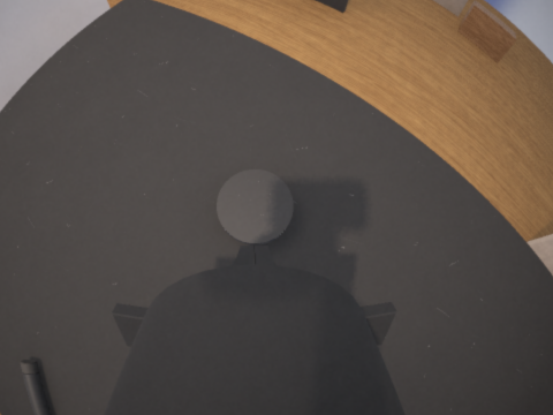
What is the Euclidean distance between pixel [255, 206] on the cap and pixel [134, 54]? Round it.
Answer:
23 cm.
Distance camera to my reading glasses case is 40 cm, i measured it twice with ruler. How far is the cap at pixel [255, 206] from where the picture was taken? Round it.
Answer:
19 cm.
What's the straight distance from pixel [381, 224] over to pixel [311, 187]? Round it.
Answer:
7 cm.
